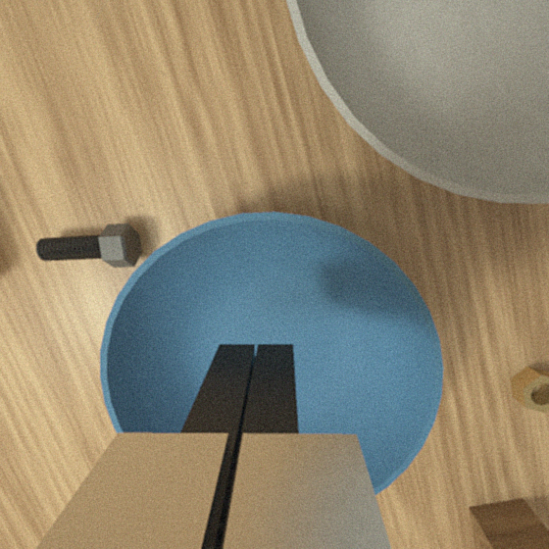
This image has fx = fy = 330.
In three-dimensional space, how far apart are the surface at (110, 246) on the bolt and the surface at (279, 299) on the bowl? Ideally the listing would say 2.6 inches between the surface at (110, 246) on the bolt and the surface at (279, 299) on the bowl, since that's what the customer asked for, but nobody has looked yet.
Roughly 3.3 inches
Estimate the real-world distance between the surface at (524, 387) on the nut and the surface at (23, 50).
Roughly 11.6 inches
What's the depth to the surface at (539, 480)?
Roughly 7.6 inches
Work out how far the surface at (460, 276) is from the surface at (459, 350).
Roughly 1.6 inches
